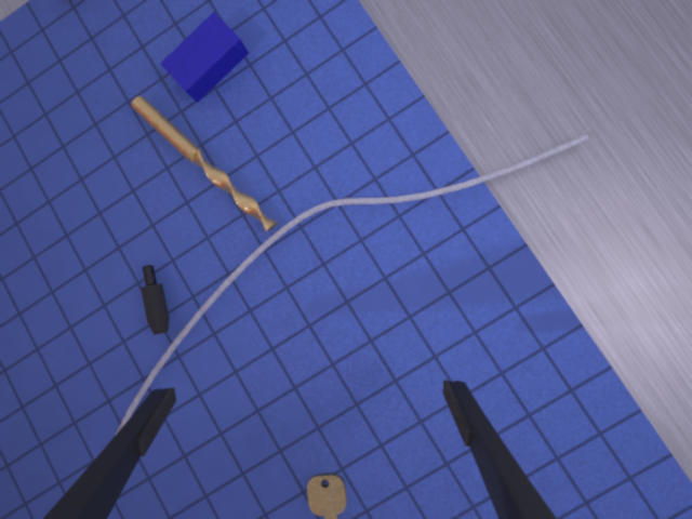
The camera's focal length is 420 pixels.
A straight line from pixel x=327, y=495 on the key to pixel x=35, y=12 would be 31.4 centimeters long.
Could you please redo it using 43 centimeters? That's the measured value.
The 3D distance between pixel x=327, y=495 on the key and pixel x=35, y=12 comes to 43 centimeters.
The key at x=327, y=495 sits 28.1 centimeters from the camera.
